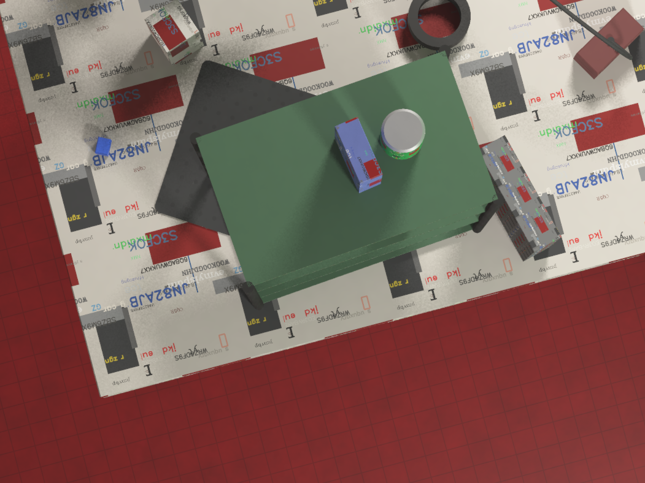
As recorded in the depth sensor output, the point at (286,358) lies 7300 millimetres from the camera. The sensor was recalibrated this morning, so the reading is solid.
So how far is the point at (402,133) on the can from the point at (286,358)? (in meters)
1.97
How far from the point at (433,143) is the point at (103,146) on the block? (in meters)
1.03
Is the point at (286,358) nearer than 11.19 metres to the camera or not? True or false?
true
